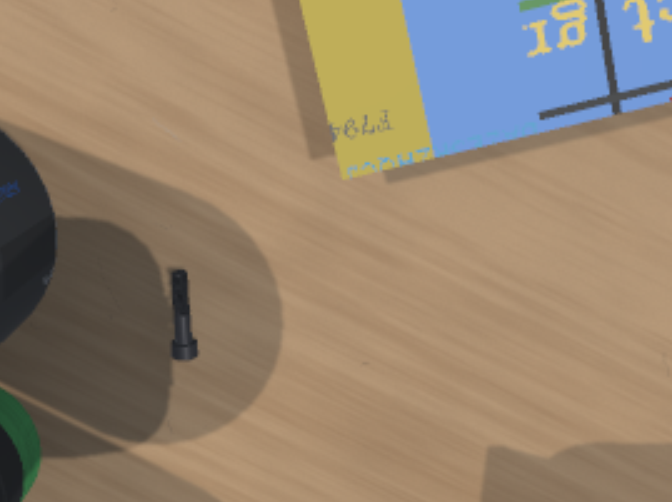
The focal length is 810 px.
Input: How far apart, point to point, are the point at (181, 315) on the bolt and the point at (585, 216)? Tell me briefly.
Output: The distance is about 11.3 centimeters.
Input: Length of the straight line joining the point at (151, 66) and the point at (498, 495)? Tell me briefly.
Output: That's roughly 16 centimeters.
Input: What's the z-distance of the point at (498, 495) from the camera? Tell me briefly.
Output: I'd estimate 24.8 centimeters.
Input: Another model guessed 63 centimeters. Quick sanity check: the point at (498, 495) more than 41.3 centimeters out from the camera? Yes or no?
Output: No
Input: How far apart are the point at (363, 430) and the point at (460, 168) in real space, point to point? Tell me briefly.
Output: 8.2 centimeters
